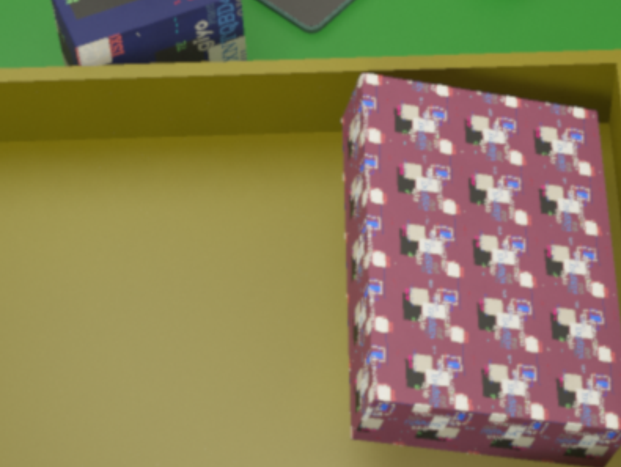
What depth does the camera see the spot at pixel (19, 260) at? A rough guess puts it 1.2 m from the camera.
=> Its depth is about 1.58 m.
